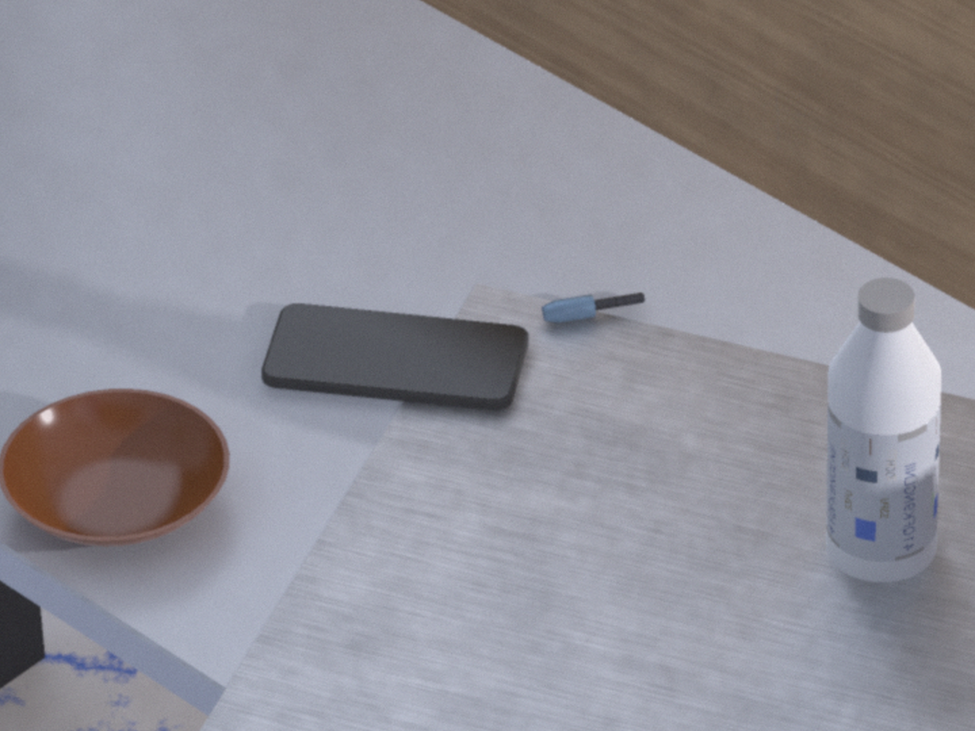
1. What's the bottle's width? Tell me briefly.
Width-wise, the bottle comes in at 0.06 m.
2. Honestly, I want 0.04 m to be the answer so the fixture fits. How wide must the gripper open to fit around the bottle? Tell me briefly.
Width-wise, the bottle comes in at 0.06 m.
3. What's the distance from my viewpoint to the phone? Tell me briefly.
The z-distance from the camera to the phone is 3.63 m.
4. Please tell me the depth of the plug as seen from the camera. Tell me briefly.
The plug sits 3.66 m from the camera.
